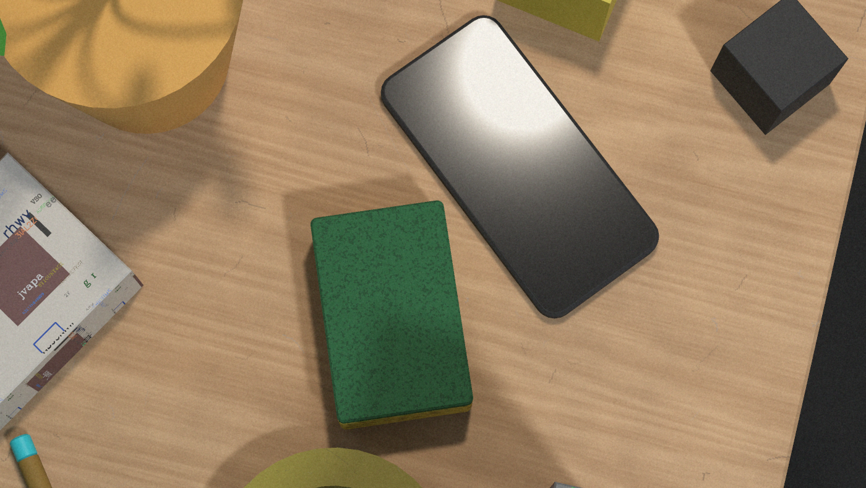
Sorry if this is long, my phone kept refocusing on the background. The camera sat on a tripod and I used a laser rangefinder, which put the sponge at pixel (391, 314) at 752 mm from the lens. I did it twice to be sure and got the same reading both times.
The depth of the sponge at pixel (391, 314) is 752 mm.
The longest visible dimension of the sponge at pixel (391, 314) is 88 mm.
